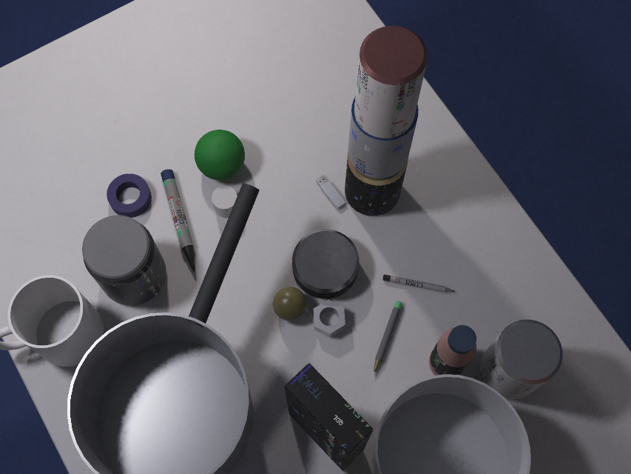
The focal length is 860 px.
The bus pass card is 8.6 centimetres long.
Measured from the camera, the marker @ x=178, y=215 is 112.5 centimetres away.
